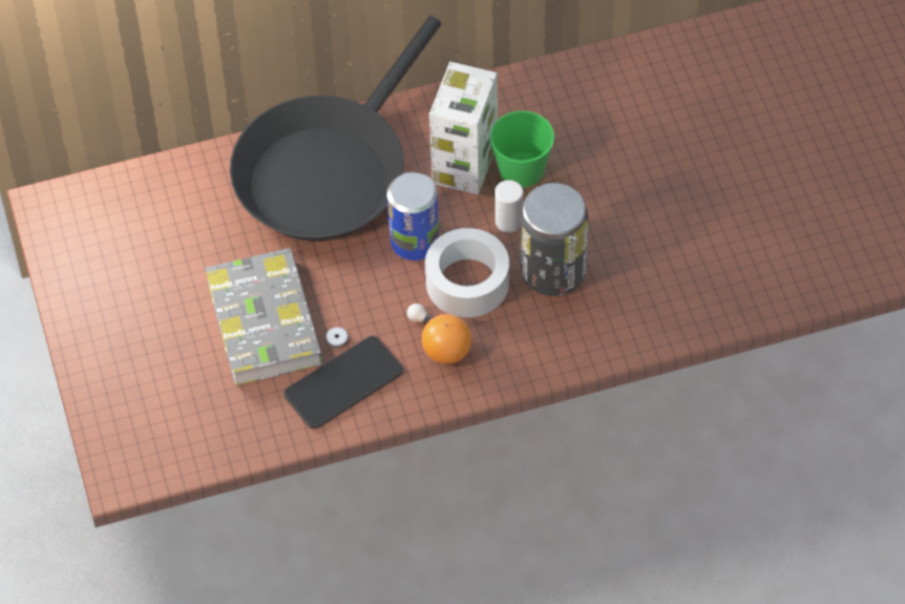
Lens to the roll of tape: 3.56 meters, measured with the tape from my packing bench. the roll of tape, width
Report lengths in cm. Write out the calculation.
Distance from the camera ≈ 356.0 cm (your figure)
Endpoints: (426, 272), (508, 272)
Size in the image = 508 - 426 = 82 px
Focal length ≈ 2840 px
Real size = distance from the camera * size in the image / focal length = 356.0 * 82 / 2840 = 10.3 cm
